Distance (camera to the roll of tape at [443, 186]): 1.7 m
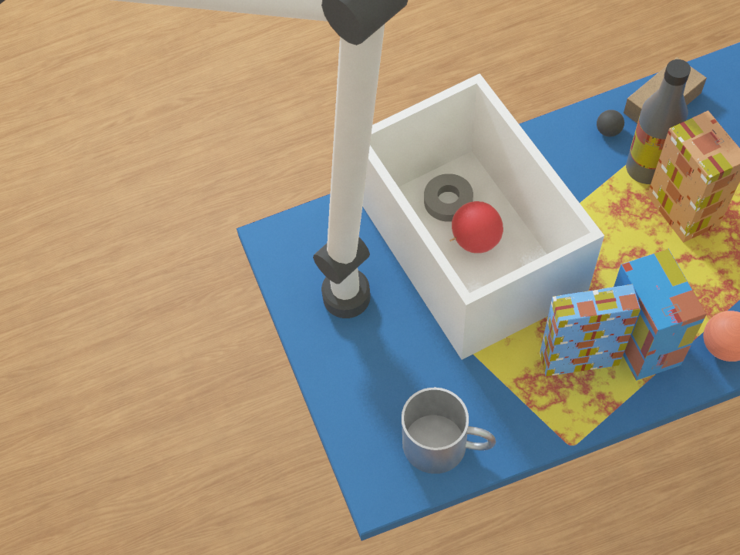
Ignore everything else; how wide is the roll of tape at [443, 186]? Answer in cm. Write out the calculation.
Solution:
Distance = 170.0 cm (your figure)
Endpoints: (428, 212), (464, 178)
Size in pixels = √((464 - 428)² + (212 - 178)²) = 50 px
Focal length ≈ 1130 px
Real size = distance · size in pixels / focal length = 170.0 · 50 / 1130 = 7.5 cm
